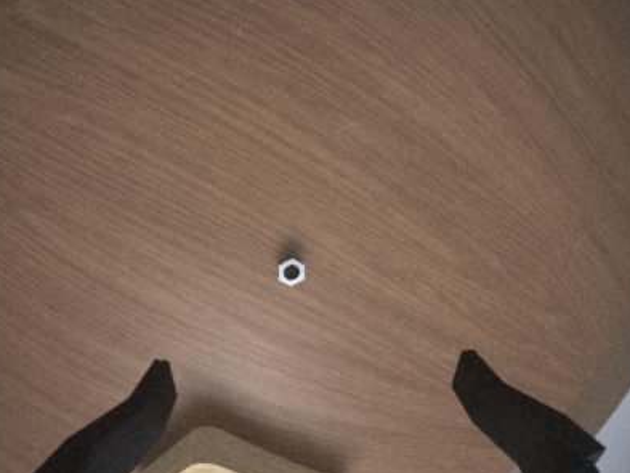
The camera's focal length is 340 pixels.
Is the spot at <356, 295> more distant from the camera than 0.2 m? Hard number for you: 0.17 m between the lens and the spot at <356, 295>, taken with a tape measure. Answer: No.
